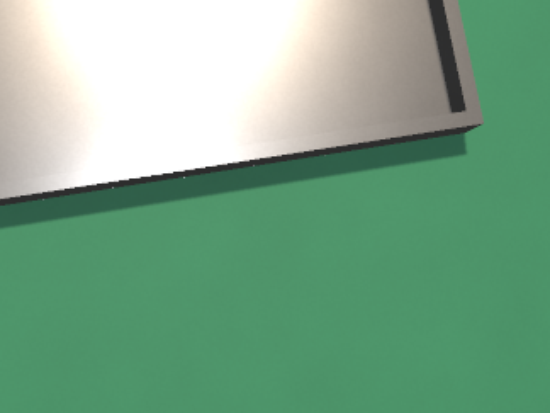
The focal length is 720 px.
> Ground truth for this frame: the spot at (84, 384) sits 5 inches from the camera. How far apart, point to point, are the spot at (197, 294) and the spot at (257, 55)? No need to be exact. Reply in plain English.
It comes to 2 inches.
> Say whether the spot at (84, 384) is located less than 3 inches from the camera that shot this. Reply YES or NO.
NO
